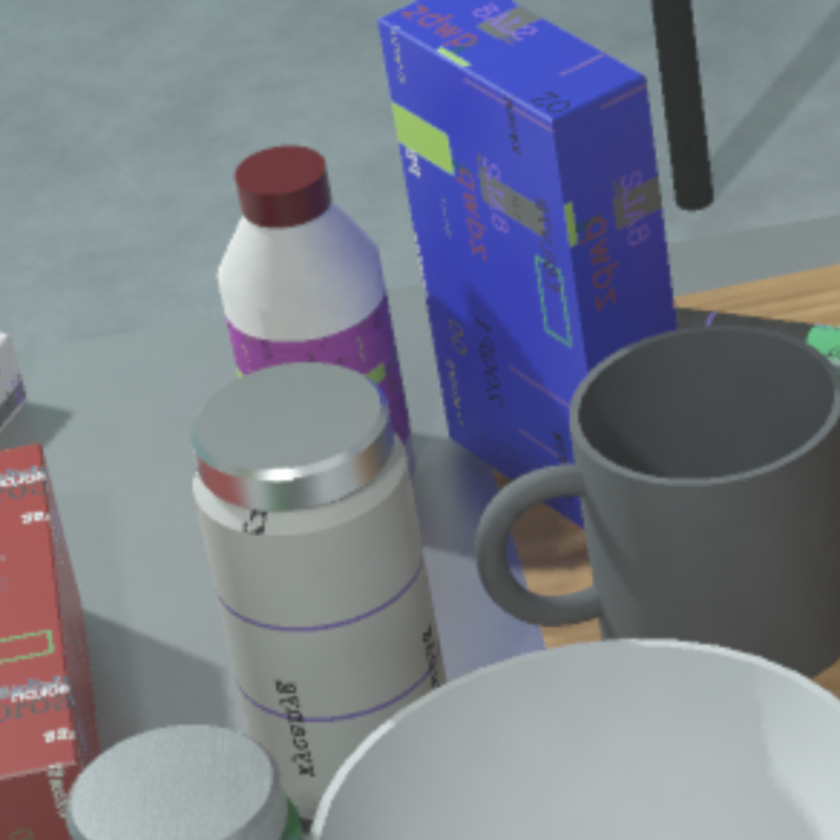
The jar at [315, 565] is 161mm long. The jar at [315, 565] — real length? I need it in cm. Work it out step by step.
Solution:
Actual size = 16.1 cm (given)
There's nothing to calculate: the length is 16.1 cm.
